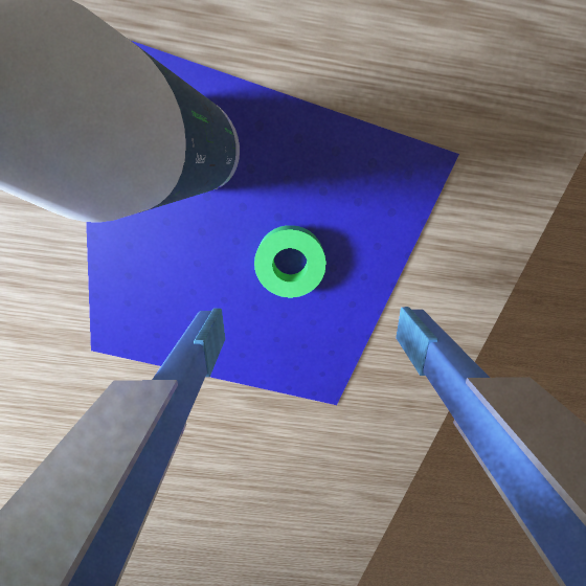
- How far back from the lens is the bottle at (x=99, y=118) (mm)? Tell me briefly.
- 78 mm or so.
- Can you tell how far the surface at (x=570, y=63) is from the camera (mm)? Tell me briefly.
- Maybe 198 mm.
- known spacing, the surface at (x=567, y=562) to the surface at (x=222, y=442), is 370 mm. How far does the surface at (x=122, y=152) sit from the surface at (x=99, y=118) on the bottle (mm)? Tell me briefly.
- I get 10 mm.
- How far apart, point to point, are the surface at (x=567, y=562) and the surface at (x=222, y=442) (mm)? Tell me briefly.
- Straight line: 370 mm.
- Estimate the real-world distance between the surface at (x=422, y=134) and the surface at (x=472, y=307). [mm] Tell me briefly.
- I get 171 mm.
